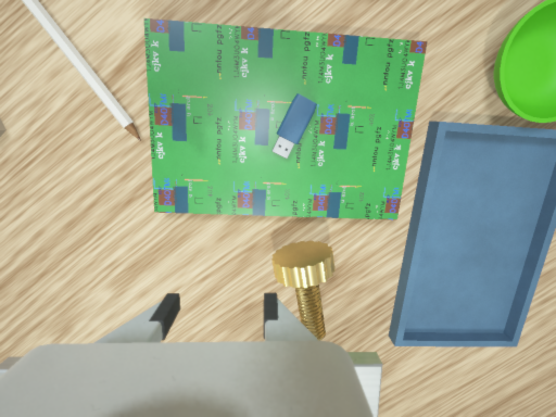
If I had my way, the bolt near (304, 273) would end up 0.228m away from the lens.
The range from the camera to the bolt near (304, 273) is 0.222m.
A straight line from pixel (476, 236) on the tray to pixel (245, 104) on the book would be 0.225m long.
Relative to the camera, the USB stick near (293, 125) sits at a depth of 0.216m.
